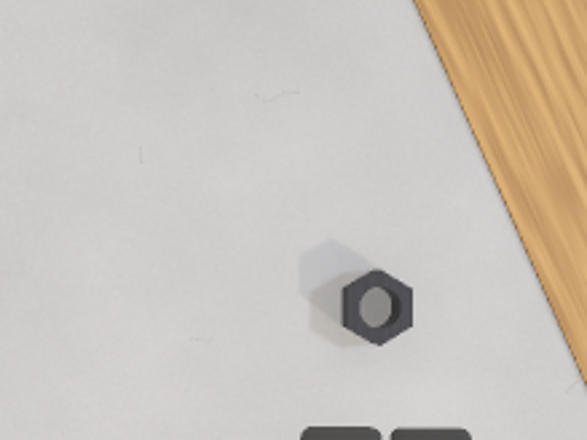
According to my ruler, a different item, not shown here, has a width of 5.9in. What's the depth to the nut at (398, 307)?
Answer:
7in.
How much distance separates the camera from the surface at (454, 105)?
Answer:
7.4in.
